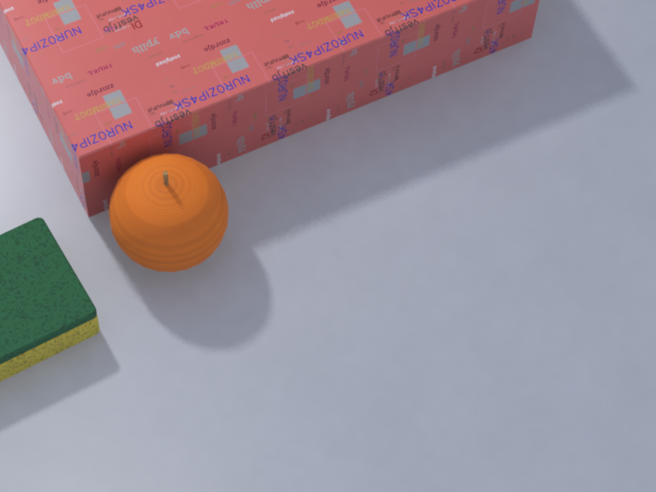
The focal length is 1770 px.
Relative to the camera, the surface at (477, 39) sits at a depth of 38.4 in.
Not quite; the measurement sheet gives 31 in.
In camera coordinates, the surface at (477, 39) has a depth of 31 in.
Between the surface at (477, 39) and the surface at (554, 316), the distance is 5.2 in.
